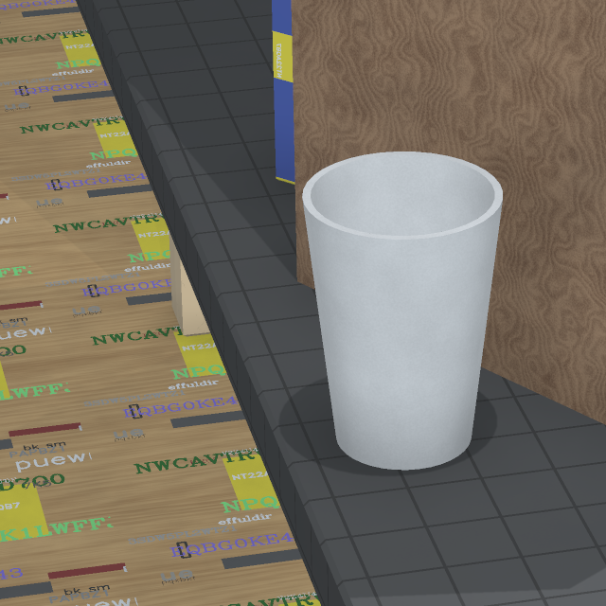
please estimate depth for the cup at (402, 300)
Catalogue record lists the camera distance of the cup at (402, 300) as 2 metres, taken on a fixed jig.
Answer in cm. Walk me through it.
Depth = 200.0 cm, as given
There's nothing to calculate: the depth is 200.0 cm.
